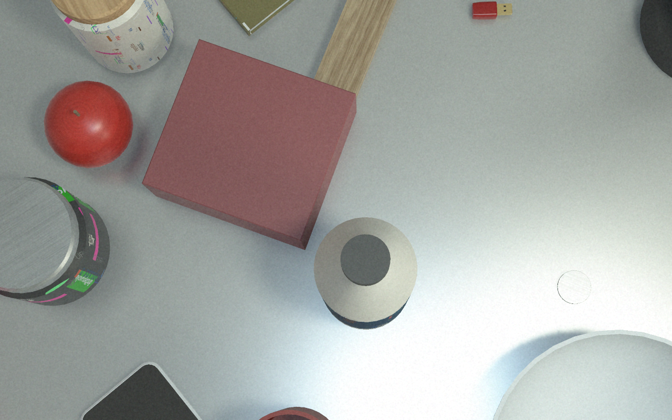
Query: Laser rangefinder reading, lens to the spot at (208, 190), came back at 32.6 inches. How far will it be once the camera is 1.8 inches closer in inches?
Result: That would be 30.8 inches.
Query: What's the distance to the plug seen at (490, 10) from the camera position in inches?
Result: Depth: 35.2 inches.
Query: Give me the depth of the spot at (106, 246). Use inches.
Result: 34.1 inches.
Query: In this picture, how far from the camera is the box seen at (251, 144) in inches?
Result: 32.8 inches from the camera.
